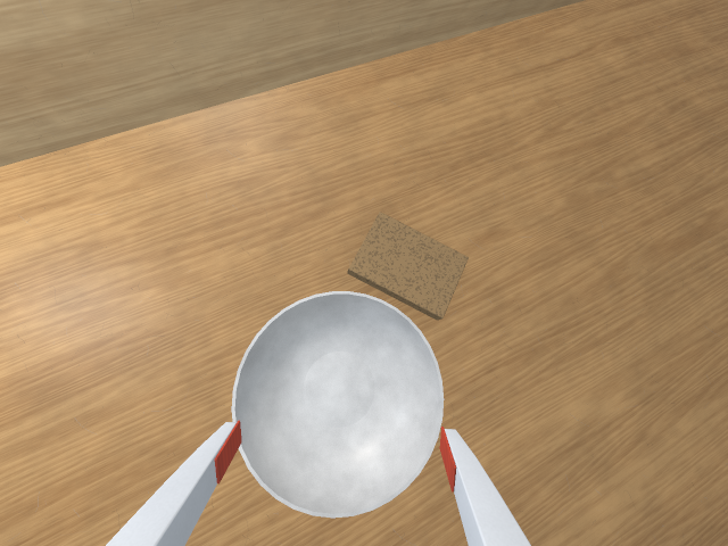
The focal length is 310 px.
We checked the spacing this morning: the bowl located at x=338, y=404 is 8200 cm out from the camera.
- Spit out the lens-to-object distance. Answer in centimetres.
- 8200 cm can't be right. It looks like about 34.3 cm.
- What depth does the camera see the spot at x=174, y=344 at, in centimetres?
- 34.4 cm.
